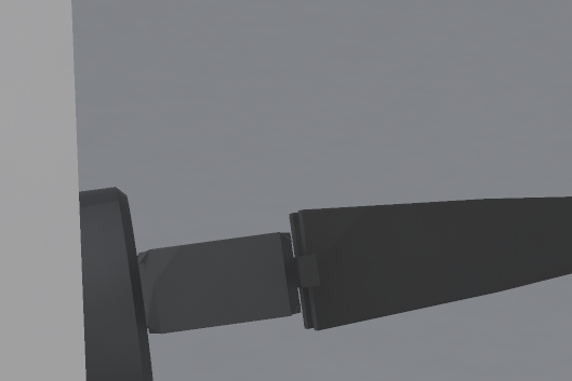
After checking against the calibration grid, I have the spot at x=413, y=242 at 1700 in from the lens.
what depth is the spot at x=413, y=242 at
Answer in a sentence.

That 1700 in doesn't fit this picture. I'd estimate 35 in.

